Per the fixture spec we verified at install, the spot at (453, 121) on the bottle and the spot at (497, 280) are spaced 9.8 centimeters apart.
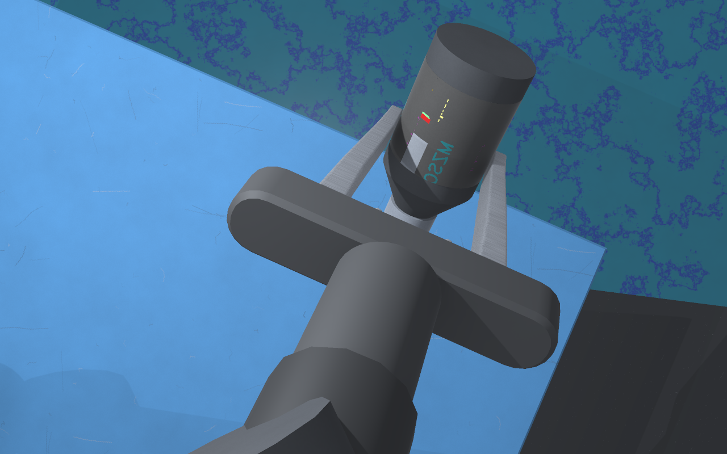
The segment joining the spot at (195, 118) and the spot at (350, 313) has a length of 43.6 centimeters.
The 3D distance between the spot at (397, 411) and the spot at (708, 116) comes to 123.2 centimeters.
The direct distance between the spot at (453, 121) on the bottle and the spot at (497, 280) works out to 9.8 centimeters.
